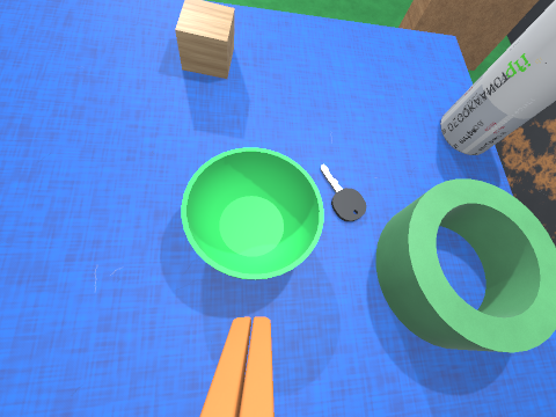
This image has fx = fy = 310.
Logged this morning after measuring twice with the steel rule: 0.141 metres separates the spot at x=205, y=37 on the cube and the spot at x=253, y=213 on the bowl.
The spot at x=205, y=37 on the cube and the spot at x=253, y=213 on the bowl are 0.141 metres apart.
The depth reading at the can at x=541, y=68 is 0.199 metres.
